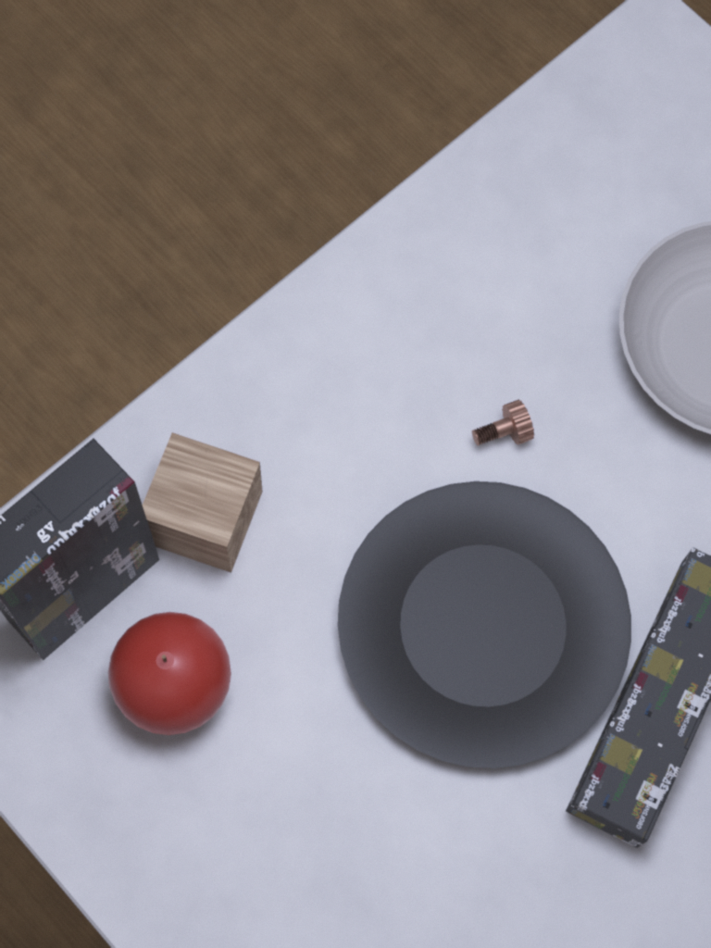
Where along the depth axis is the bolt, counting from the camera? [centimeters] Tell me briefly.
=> Roughly 112.5 centimetres.
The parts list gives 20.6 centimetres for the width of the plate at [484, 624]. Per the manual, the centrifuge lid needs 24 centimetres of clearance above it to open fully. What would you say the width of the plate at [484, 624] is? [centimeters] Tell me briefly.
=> 20.6 centimetres
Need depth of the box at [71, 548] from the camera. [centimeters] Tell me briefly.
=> The depth is 104.4 centimetres.
